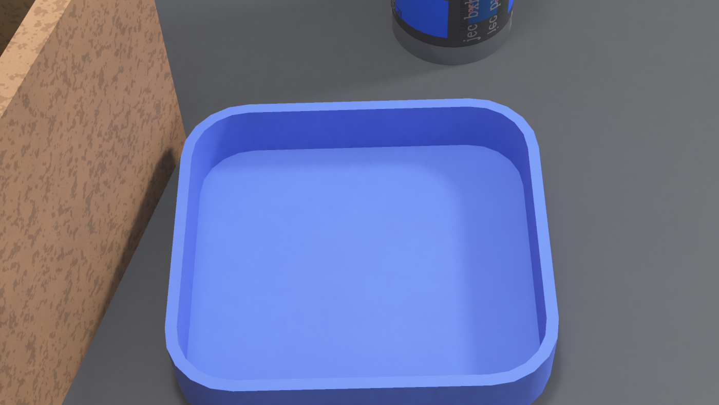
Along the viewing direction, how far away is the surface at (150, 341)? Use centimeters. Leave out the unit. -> 61.2
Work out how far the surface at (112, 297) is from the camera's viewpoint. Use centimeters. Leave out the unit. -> 62.6
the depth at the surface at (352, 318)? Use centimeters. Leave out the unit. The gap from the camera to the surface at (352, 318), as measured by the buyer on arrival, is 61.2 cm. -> 61.2
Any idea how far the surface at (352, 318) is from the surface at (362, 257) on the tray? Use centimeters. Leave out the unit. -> 3.6
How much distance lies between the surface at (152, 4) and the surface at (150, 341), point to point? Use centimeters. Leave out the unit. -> 16.2
